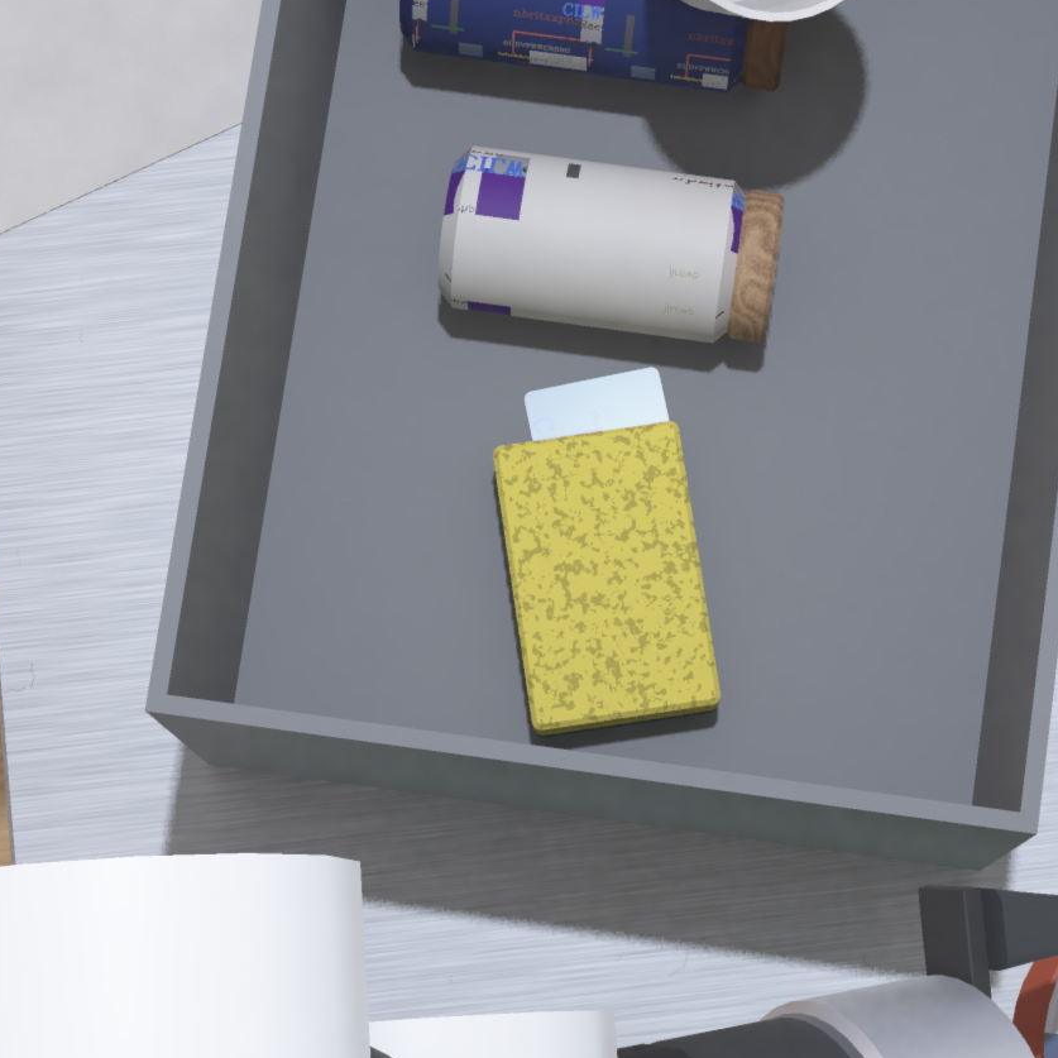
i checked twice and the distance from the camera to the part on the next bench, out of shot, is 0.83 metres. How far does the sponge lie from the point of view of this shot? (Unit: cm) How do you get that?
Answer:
Physical size: about 7.1 cm
Edges: (514, 592), (699, 565)
Apparent size = sqrt((699 - 514)^2 + (592 - 565)^2) = 187 px
Focal length: about 3210 px
Depth = focal length * physical size / apparent size = 3210 * 7.1 / 187 = 121.9 cm
